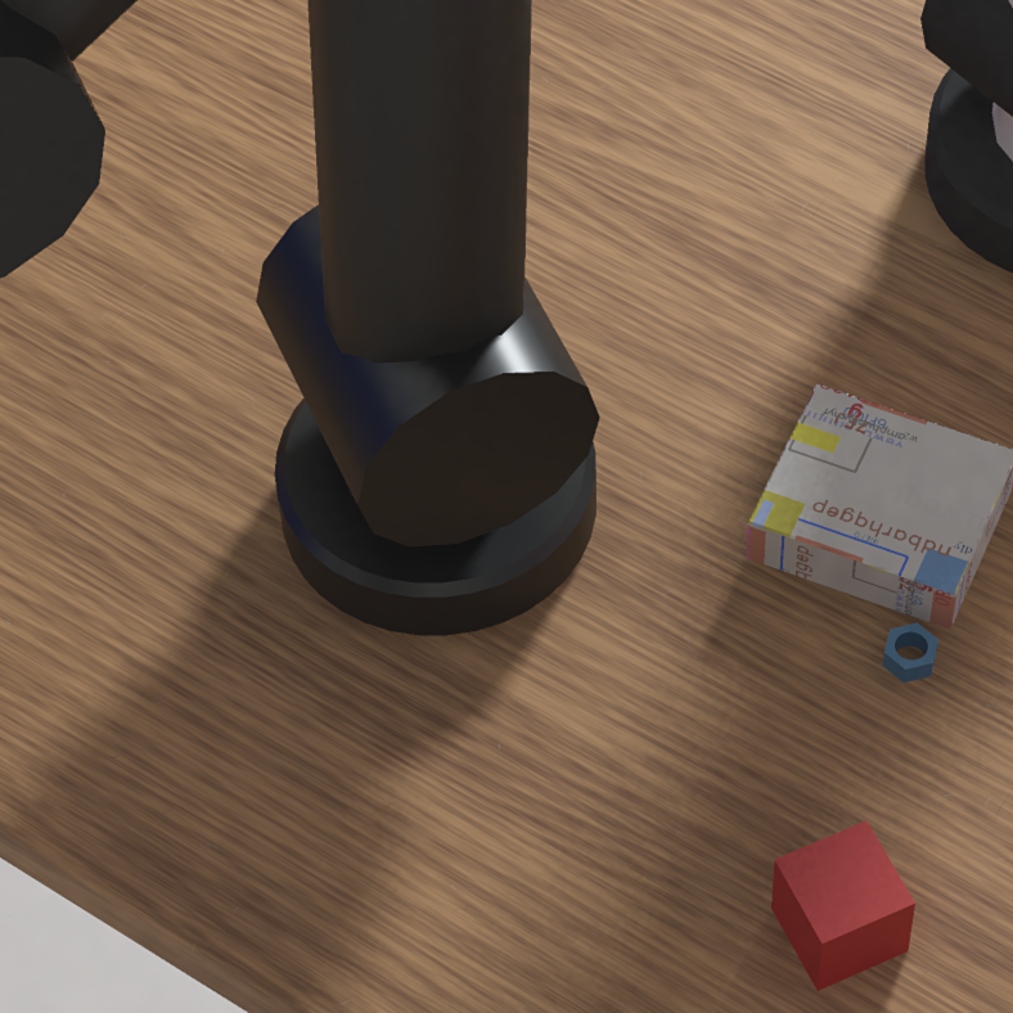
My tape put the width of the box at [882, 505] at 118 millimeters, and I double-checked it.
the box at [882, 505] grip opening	118 millimeters
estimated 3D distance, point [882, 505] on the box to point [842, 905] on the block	244 millimeters
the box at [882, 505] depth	1644 millimeters
